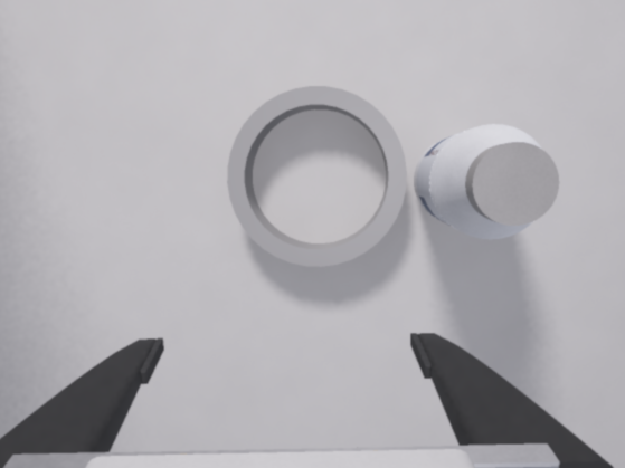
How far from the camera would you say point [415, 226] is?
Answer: 31 centimetres.
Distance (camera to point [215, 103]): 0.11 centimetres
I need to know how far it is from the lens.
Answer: Roughly 31 centimetres. The 0.11 centimetres figure must have the wrong number or unit.
